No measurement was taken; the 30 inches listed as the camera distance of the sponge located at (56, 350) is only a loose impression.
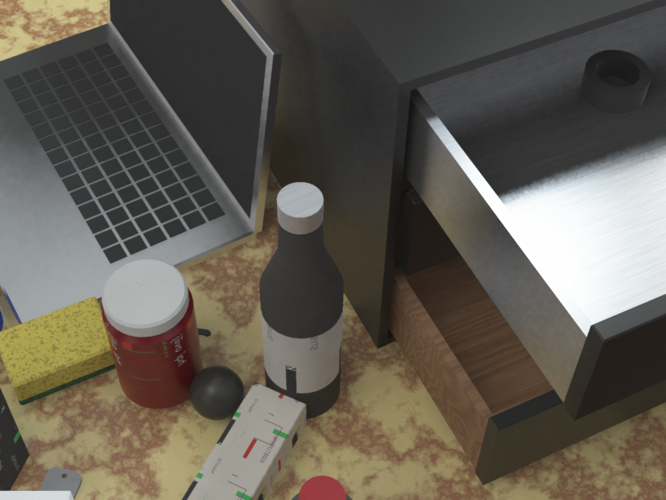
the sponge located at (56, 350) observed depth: 34 inches.
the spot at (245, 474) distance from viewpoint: 32 inches.
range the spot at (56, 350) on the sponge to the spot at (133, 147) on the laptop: 9 inches.
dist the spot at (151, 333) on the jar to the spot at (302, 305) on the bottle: 5 inches.
